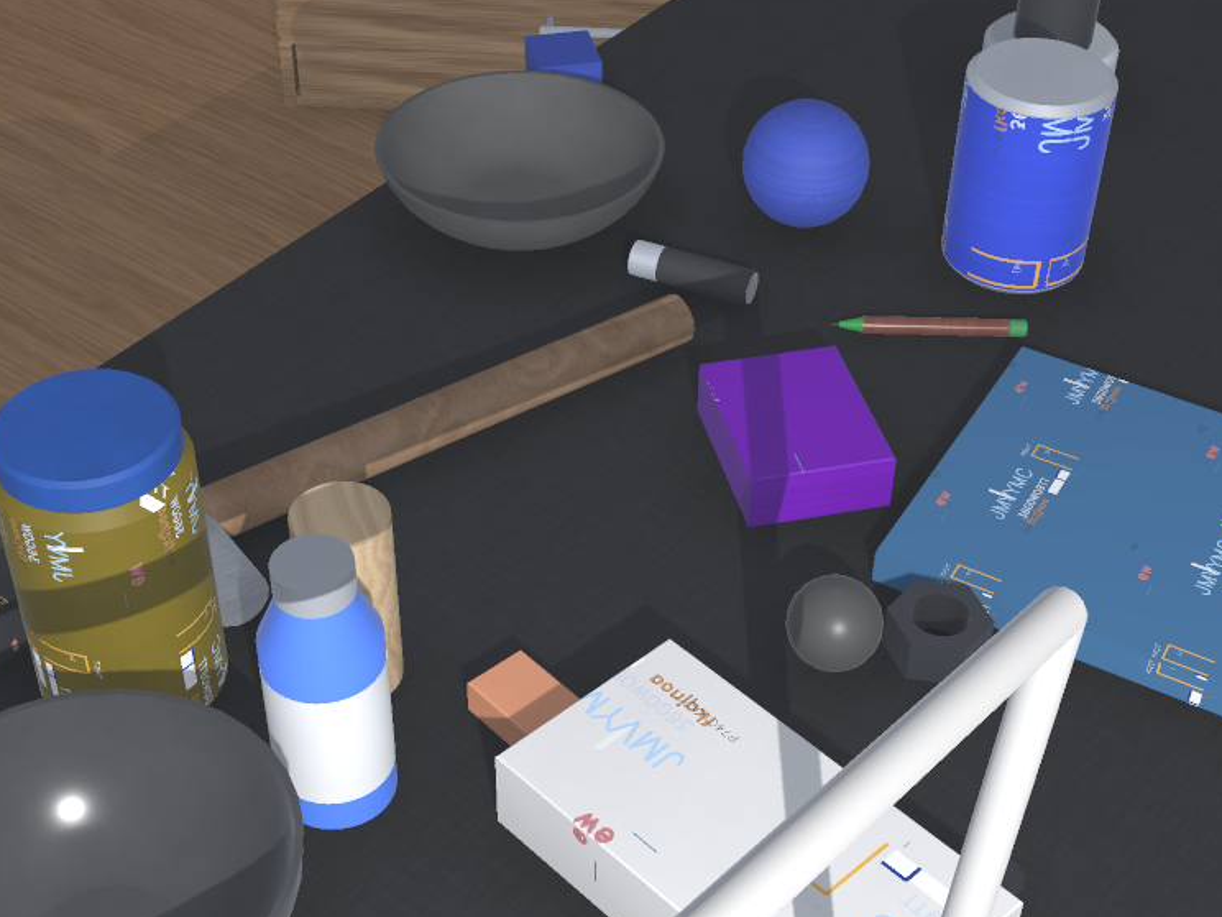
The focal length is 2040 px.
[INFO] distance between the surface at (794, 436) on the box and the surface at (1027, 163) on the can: 0.197 m
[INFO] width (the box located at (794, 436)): 0.073 m
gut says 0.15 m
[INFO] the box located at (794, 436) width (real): 0.073 m
